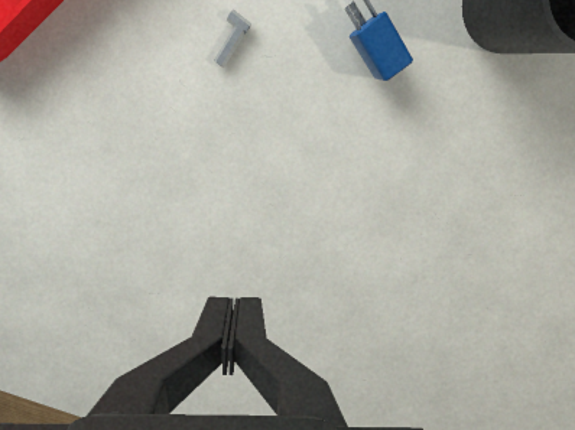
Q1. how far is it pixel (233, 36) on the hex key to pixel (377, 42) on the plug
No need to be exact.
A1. 10 centimetres.

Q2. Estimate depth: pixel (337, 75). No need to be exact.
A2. 27 centimetres.

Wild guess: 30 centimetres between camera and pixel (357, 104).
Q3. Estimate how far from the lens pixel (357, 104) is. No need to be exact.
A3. 28 centimetres.

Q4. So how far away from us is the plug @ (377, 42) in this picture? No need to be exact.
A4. 24 centimetres.

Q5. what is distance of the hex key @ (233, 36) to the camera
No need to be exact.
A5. 25 centimetres.

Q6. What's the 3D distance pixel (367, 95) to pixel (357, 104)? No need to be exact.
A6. 1 centimetre.

